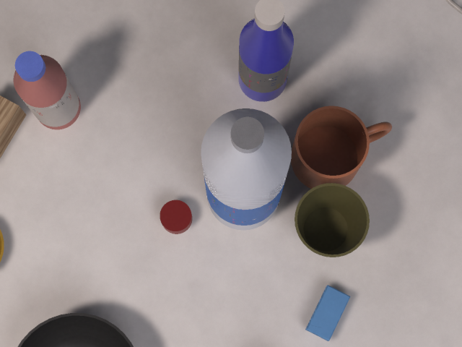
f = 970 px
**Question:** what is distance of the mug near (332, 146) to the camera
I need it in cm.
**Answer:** 117.7 cm

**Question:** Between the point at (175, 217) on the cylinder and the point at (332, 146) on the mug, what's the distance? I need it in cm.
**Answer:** 20.9 cm

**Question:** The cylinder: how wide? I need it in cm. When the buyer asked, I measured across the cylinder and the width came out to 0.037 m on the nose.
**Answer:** 3.7 cm

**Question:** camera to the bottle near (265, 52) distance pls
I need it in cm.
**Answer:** 102.4 cm

